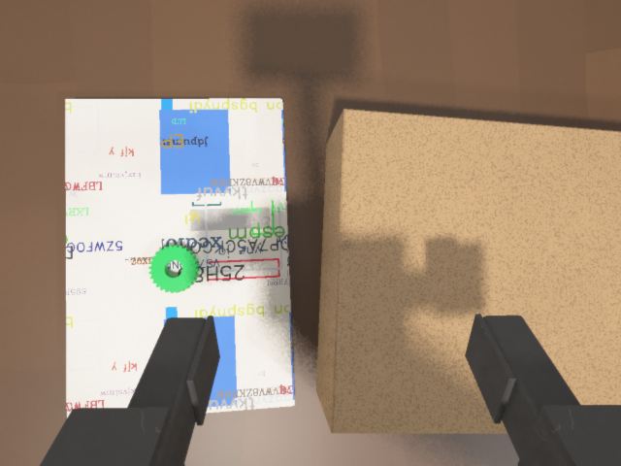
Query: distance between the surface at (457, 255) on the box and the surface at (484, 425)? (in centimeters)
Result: 8.1 centimetres
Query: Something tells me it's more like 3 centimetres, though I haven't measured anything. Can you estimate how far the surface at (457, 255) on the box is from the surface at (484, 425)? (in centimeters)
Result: 8.1 centimetres
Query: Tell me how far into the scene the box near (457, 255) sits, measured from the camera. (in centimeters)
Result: 19.5 centimetres
